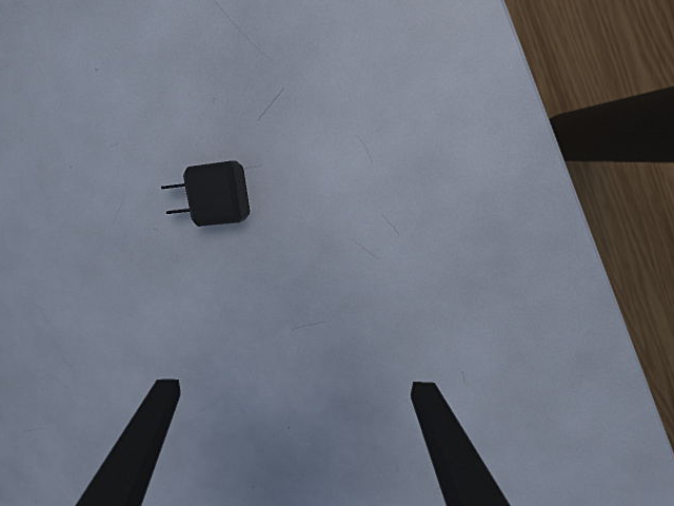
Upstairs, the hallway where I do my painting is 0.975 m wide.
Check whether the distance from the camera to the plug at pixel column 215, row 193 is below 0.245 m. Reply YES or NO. YES
